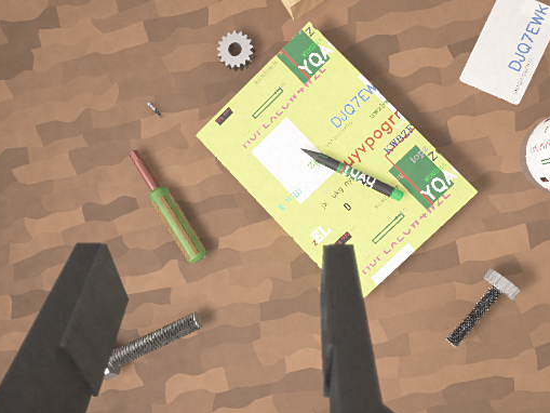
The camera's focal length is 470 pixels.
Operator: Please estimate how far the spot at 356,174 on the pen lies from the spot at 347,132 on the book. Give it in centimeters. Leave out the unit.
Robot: 3.8
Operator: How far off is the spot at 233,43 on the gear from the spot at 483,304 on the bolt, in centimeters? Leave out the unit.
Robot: 30.7
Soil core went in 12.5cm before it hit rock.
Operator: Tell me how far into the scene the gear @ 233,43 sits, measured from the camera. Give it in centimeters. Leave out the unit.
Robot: 42.1
